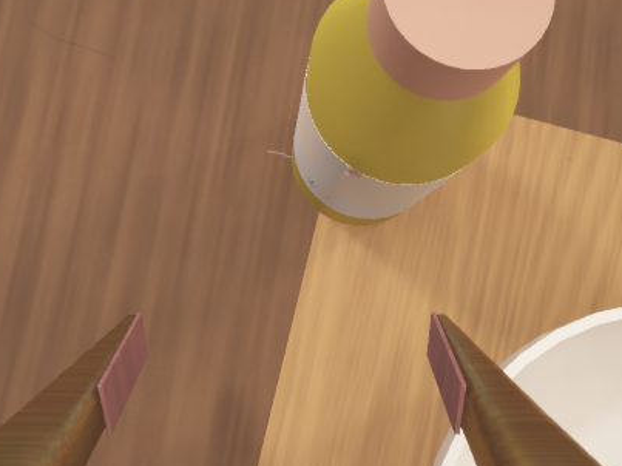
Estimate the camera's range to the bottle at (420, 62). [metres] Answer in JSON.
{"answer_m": 0.092}
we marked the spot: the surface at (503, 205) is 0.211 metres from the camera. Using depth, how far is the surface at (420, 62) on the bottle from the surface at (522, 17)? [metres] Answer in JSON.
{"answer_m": 0.02}
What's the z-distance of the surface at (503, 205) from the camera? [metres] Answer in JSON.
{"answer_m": 0.211}
